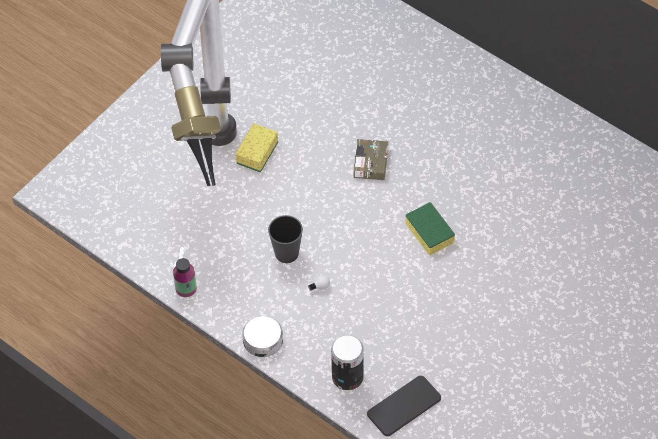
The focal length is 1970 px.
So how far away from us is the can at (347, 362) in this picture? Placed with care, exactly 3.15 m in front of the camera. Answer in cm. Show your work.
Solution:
Distance from the camera = 315.0 cm (given)
There's nothing to calculate: the depth is 315.0 cm.
